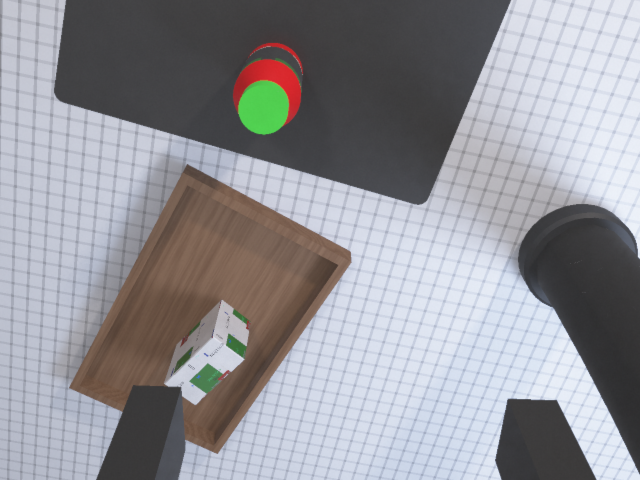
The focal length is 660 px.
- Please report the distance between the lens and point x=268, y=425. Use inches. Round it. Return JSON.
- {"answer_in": 25}
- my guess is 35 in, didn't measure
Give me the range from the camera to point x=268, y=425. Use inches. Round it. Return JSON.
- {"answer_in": 25}
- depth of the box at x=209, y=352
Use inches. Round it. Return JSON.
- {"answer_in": 21}
